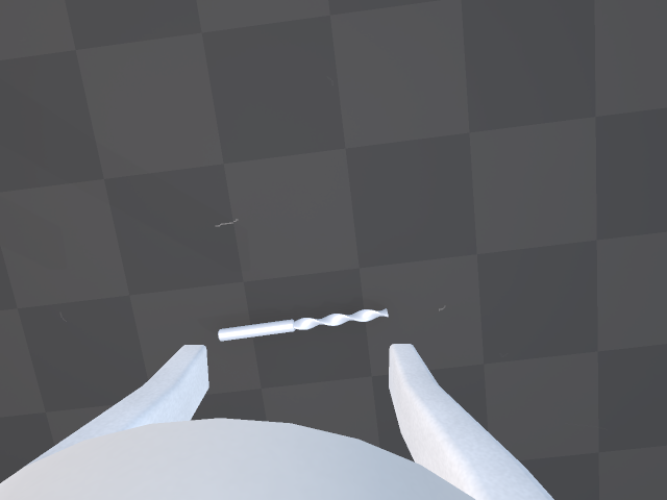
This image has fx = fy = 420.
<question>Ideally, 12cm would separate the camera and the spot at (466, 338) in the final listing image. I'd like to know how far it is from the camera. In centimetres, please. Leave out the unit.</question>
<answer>14.9</answer>
